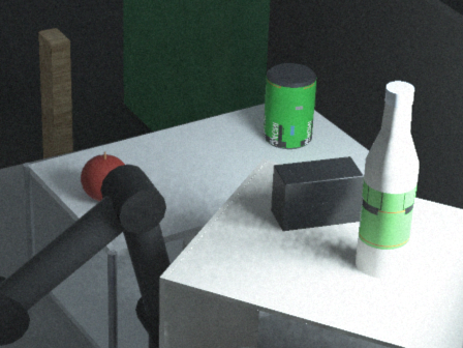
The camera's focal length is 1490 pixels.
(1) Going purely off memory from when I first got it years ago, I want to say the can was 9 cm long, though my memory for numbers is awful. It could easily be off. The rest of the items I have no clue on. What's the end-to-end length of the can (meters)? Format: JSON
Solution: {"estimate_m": 0.13}
